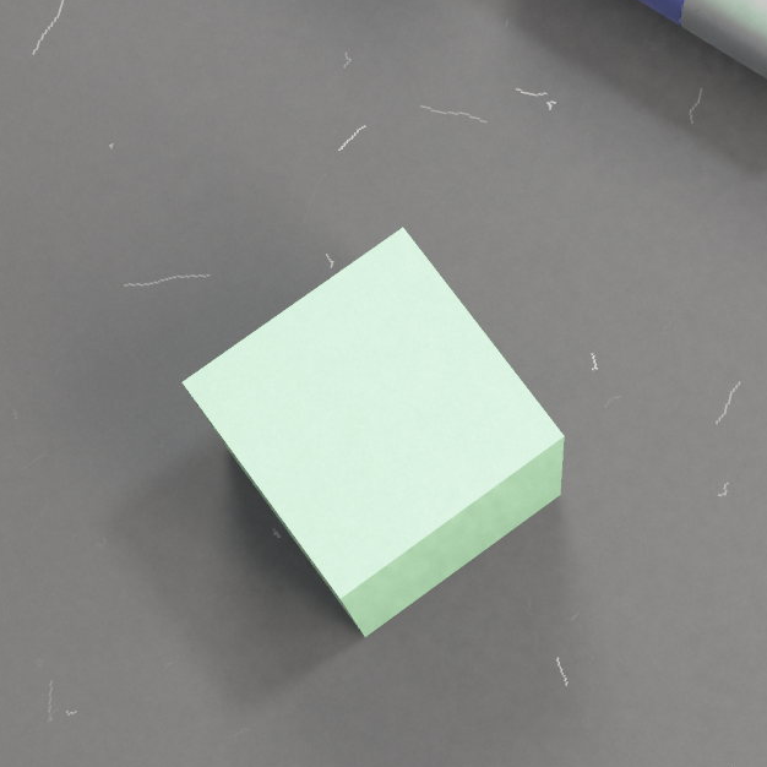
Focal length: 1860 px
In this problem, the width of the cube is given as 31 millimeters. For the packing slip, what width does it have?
31 millimeters
